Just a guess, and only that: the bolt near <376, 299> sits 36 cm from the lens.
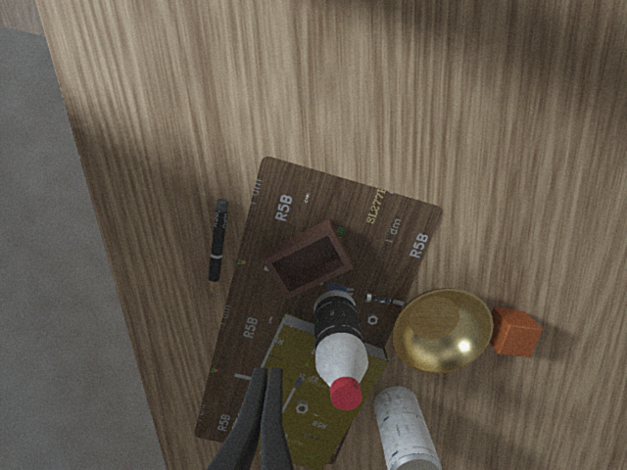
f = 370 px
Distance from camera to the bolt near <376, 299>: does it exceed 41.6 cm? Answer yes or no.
Yes

